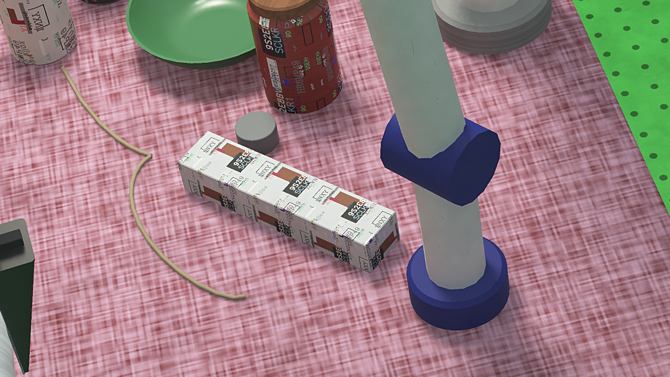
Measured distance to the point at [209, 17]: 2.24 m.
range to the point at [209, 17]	2.24 m
